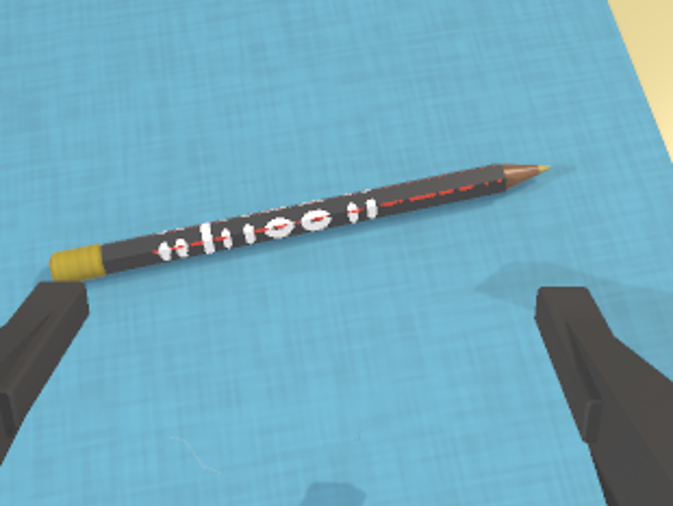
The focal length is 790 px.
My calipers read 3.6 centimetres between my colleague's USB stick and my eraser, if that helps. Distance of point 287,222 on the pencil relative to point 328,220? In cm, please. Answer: approx. 1.1 centimetres
